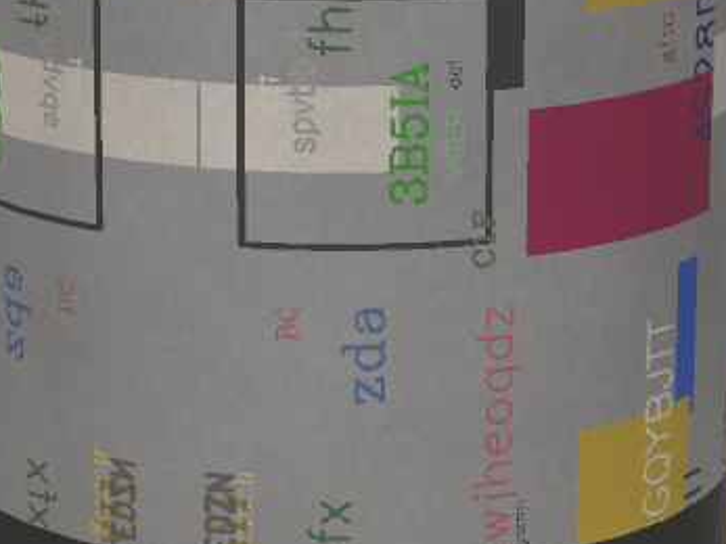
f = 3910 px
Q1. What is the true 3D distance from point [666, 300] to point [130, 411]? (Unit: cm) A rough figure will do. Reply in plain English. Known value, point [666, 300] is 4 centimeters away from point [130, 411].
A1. Measured point to point, point [666, 300] and point [130, 411] are 4 centimeters apart.

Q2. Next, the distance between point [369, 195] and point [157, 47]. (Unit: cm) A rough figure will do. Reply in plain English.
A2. The direct distance between point [369, 195] and point [157, 47] works out to 2 centimeters.

